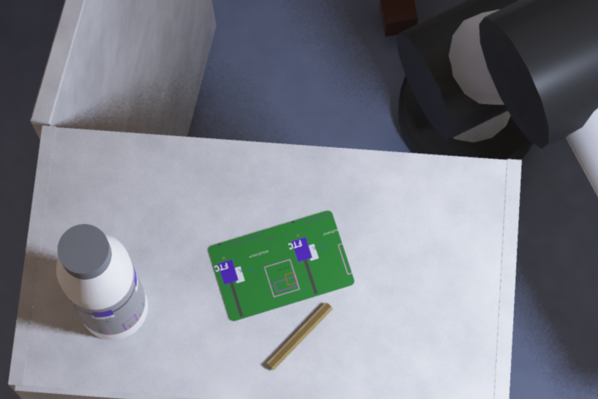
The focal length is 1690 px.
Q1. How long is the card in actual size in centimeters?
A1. 8.6 cm

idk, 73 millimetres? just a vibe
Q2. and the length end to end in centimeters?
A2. 8.6 cm

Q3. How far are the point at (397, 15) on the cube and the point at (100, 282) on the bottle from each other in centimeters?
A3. 78.1 cm

